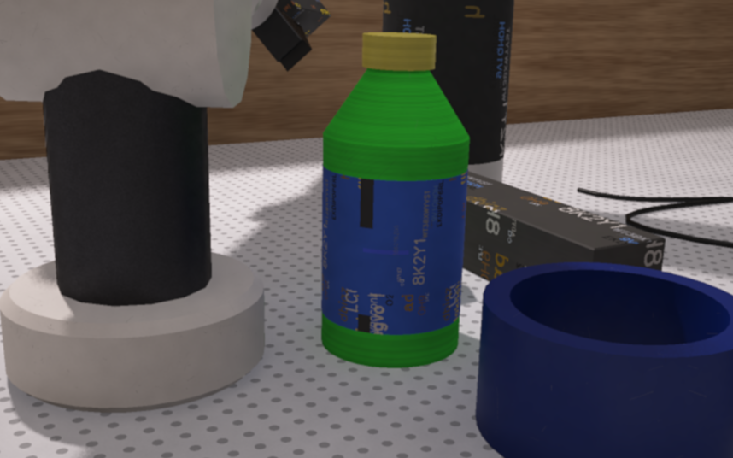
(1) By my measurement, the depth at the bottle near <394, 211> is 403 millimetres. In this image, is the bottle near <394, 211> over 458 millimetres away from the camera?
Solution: nope
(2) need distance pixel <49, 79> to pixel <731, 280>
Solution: 426 millimetres
